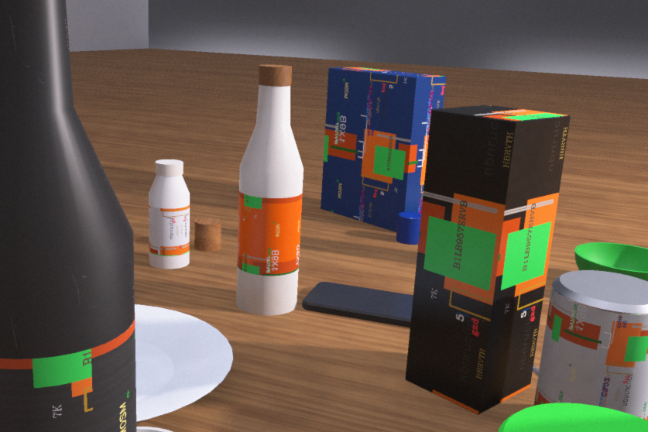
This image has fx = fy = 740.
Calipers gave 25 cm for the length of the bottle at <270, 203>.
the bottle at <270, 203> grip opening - 6 cm.
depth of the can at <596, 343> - 51 cm.
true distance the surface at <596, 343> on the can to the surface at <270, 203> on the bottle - 33 cm.
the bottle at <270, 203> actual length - 25 cm.
